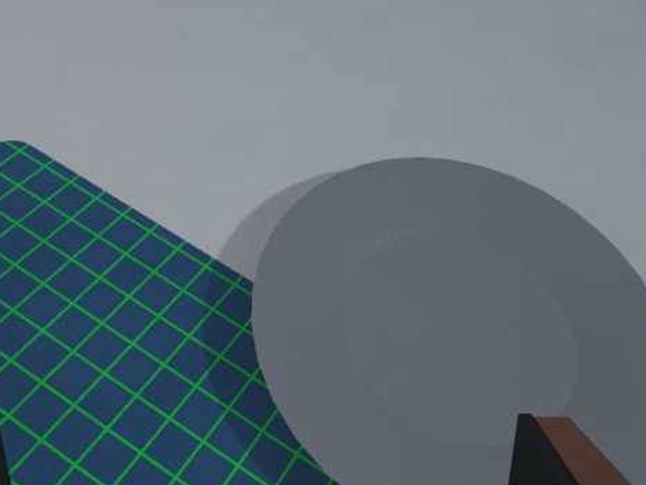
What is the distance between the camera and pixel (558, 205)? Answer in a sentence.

Relative to the camera, pixel (558, 205) sits at a depth of 31 cm.

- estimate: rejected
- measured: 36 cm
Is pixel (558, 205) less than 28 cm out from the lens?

no

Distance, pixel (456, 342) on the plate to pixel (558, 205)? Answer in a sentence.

The straight-line distance between pixel (456, 342) on the plate and pixel (558, 205) is 12 cm.

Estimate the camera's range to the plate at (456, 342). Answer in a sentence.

Measured from the camera, the plate at (456, 342) is 30 cm away.

